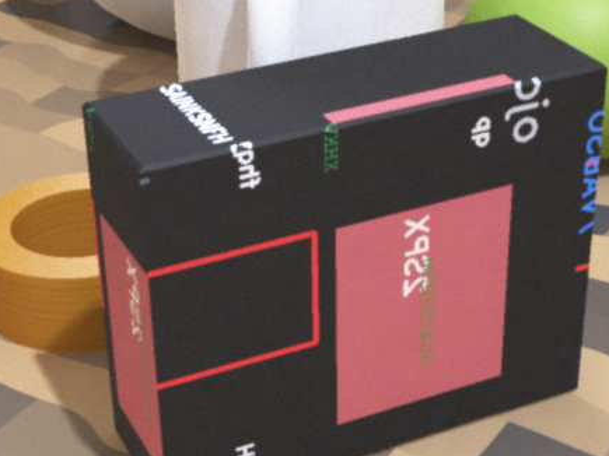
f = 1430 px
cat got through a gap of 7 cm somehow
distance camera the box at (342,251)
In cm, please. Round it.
25
